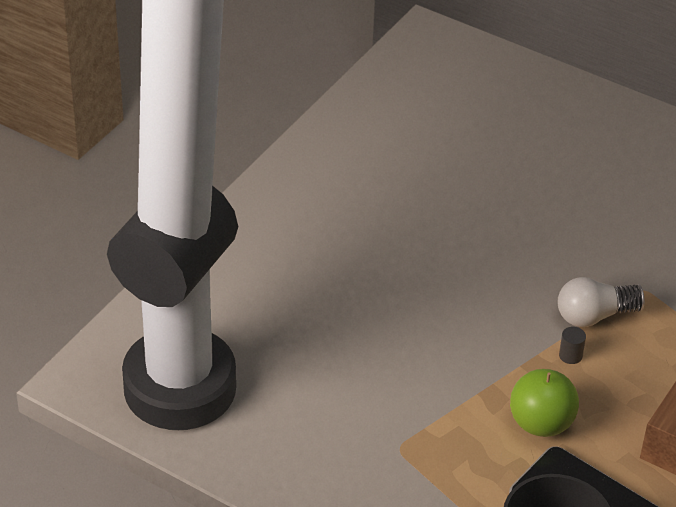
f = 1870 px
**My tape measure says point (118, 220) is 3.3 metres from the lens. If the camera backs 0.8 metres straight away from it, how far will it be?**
4.1 metres

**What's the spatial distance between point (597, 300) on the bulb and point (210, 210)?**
0.4 metres

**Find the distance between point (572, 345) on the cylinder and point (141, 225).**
0.5 metres

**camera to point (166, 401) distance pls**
1.8 metres

